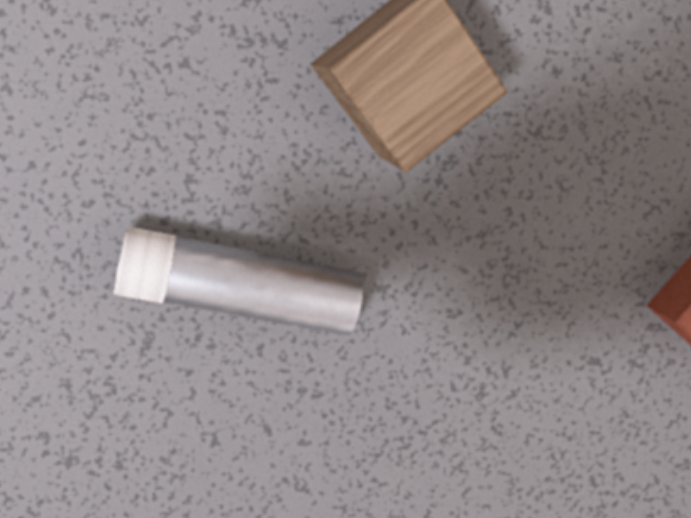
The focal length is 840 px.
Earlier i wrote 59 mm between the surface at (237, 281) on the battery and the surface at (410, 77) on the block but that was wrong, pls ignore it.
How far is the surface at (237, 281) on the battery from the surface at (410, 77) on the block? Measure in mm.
68 mm.
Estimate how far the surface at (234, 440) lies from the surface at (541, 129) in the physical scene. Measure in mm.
128 mm.
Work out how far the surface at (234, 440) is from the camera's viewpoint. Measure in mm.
250 mm.
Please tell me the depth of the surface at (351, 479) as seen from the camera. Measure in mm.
261 mm.
